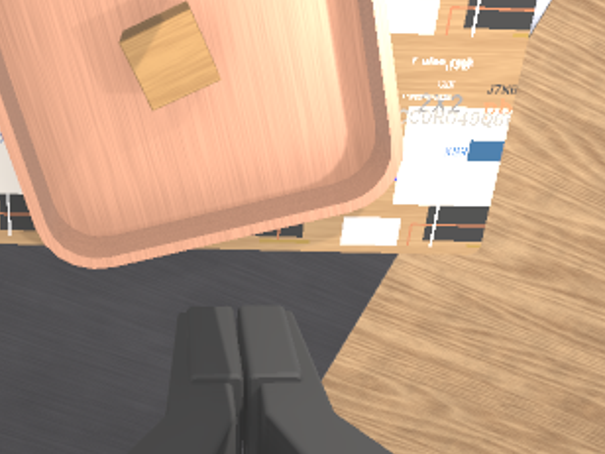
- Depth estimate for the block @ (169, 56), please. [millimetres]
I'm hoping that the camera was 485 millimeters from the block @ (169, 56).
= 386
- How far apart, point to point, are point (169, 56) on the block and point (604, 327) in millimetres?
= 1359
